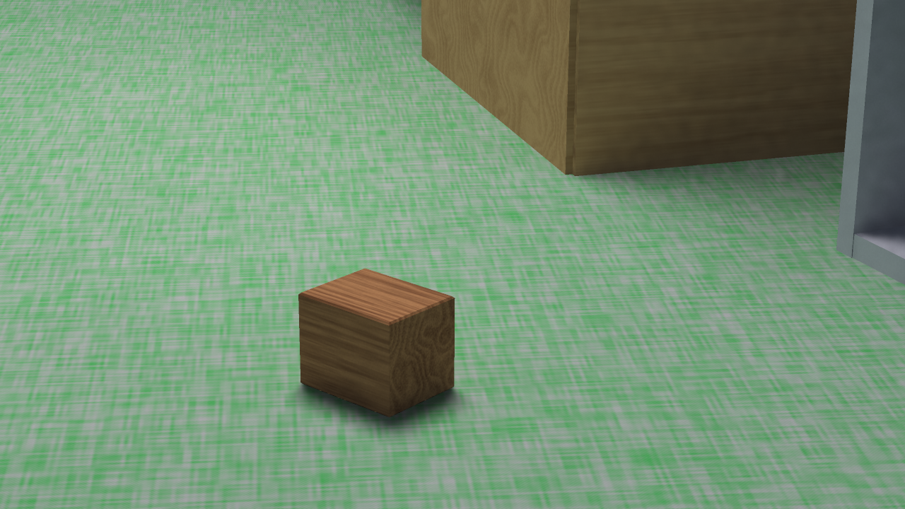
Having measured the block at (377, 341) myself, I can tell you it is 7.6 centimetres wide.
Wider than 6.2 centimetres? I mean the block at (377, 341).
Yes
